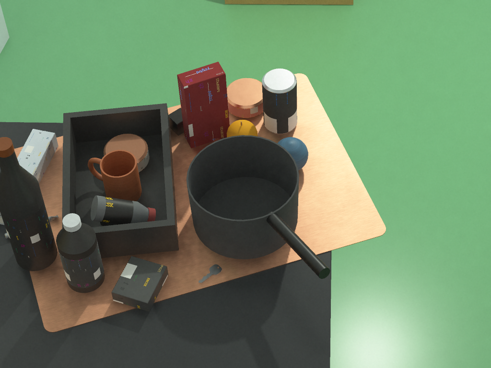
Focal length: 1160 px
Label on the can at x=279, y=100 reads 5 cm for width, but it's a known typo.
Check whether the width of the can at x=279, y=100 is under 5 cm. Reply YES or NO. NO.
